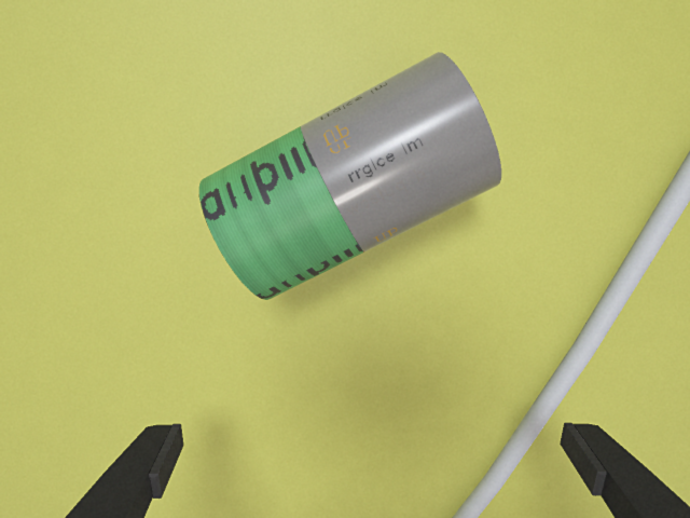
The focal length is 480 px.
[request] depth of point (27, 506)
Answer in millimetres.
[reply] 163 millimeters
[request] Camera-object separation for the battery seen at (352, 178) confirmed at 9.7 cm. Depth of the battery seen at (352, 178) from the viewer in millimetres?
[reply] 97 millimeters
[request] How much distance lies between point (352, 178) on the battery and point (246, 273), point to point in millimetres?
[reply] 30 millimeters
